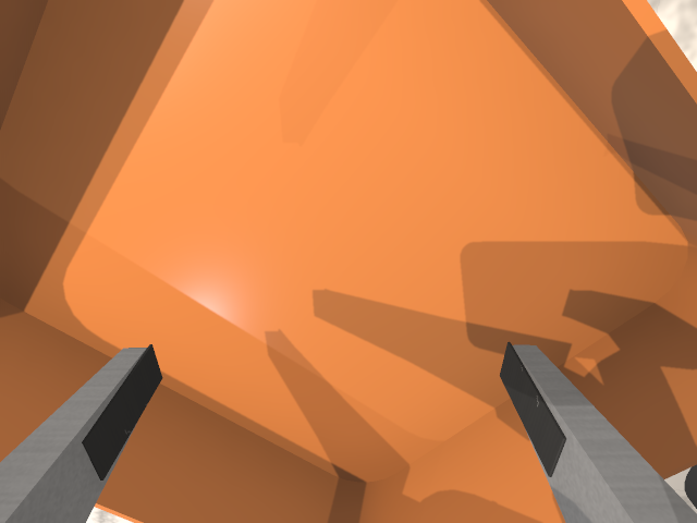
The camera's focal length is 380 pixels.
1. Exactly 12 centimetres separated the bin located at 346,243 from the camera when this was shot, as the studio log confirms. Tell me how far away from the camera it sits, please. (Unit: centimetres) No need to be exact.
12
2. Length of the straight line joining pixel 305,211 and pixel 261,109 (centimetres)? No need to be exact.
3
